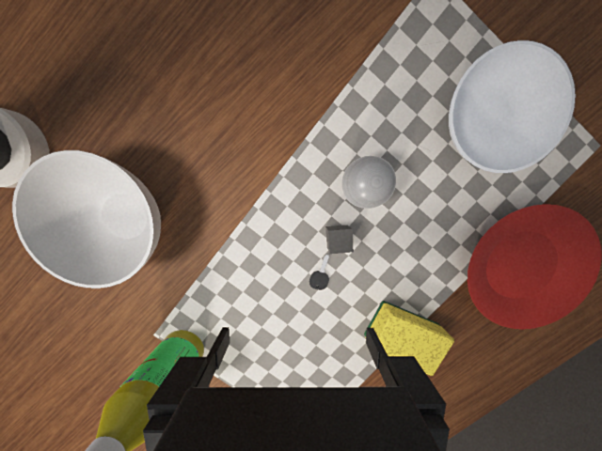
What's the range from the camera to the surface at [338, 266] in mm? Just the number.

280

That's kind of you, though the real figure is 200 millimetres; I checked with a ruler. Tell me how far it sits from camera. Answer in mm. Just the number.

200

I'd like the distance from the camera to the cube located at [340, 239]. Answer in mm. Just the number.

175

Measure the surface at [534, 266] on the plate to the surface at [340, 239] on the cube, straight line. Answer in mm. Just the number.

187

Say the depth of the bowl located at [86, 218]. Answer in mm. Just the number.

187

